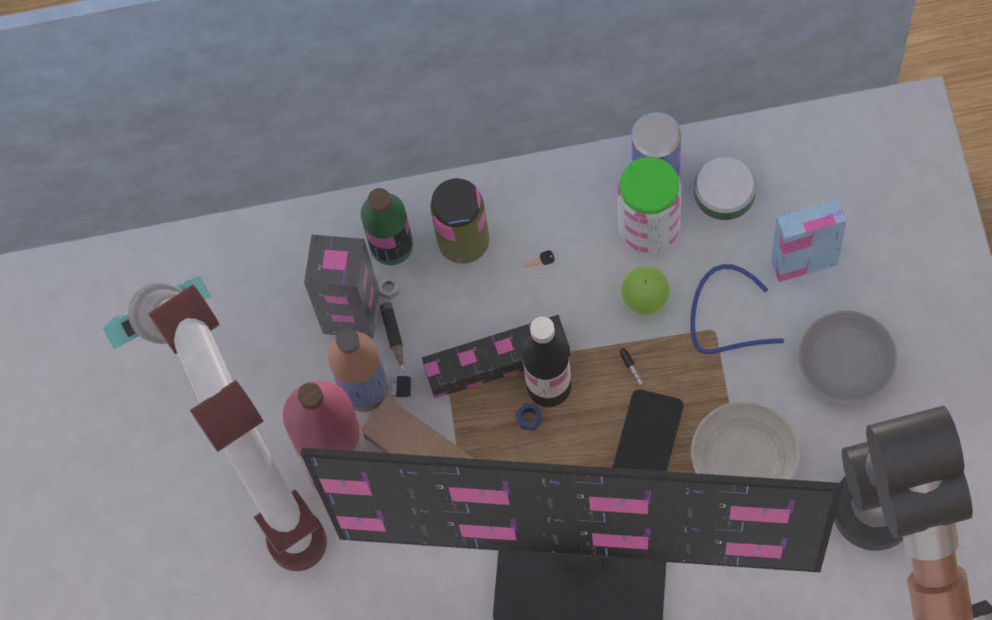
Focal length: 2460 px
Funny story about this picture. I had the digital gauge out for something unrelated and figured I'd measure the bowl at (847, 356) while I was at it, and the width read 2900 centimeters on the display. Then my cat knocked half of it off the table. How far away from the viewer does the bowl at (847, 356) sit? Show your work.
2900 centimeters can't be right, so I'll go by the picture.
True size ≈ 13.0 cm
Opposite edges: (798, 356), (897, 356)
Size in the image = 897 − 798 = 99 px
Distance from the camera = focal length × true size / size in the image = 2460 × 13.0 / 99 = 323.0 cm
